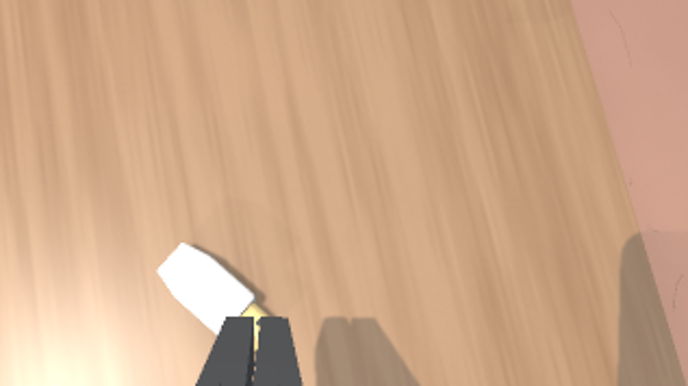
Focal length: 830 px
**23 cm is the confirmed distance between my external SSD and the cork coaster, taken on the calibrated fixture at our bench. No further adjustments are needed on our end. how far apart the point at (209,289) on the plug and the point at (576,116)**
8.7 cm

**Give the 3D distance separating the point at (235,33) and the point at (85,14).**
3.4 cm

